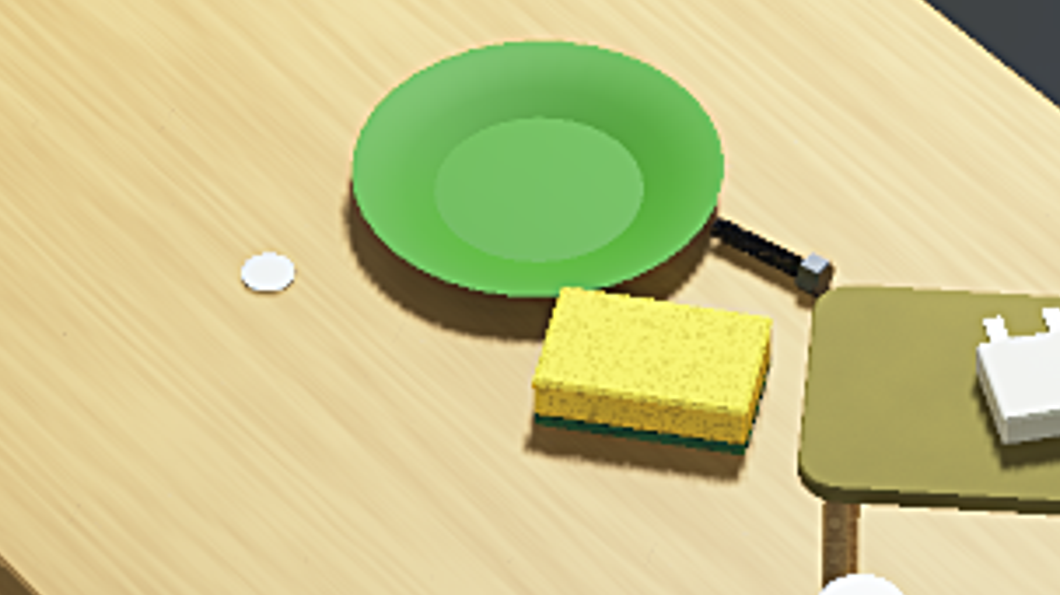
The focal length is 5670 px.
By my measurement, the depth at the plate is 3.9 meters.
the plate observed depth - 3.9 meters
